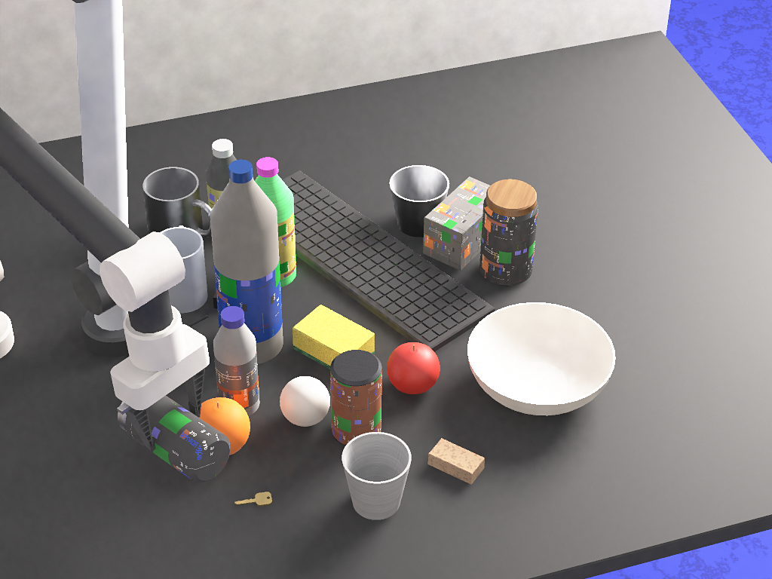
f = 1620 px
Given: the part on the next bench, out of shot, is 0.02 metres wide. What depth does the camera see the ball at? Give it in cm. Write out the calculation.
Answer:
Physical size ≈ 6.5 cm
Edges: (280, 401), (329, 401)
Apparent size = 329 - 280 = 49 px
Distance from the camera = focal length × physical size / apparent size = 1620 × 6.5 / 49 = 214.9 cm
